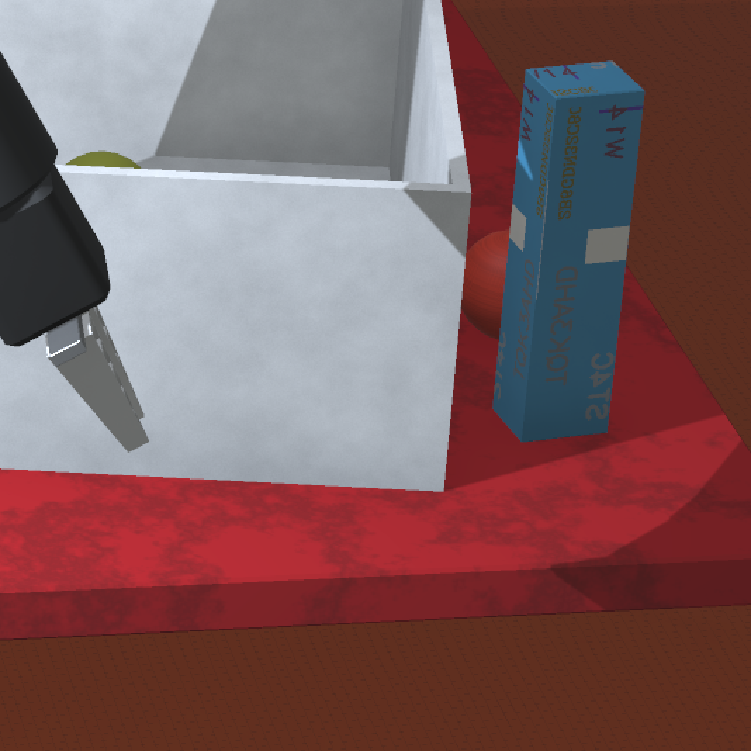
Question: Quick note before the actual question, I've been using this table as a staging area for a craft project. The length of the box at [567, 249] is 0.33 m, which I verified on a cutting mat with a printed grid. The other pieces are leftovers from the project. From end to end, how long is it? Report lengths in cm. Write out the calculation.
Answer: Actual size ≈ 33.0 cm (from the question)
Answer: 33.0 cm
